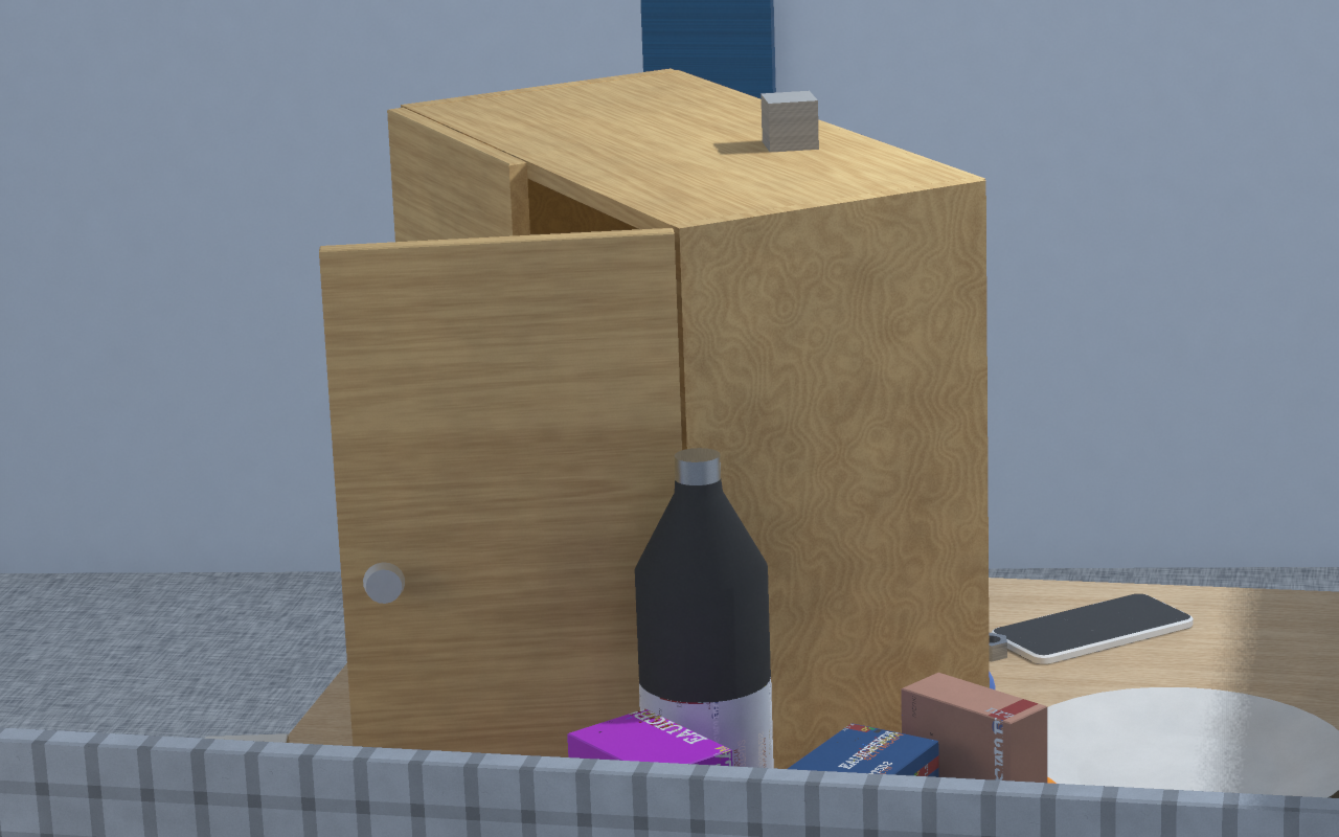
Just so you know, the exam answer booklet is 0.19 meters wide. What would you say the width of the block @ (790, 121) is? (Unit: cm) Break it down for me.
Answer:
Distance from the camera ≈ 236.3 cm
Endpoints: (762, 122), (817, 120)
Size in the image = √((817 − 762)² + (122 − 120)²) = 55 px
Focal length ≈ 3290 px
True size = distance from the camera × size in the image ÷ focal length = 236.3 × 55 ÷ 3290 = 4.0 cm
